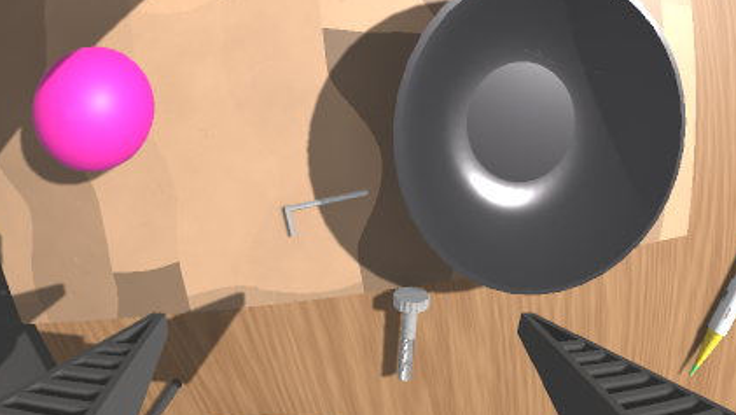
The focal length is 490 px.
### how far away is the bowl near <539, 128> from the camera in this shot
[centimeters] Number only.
24.1

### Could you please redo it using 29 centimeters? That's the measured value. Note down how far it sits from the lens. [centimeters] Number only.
29

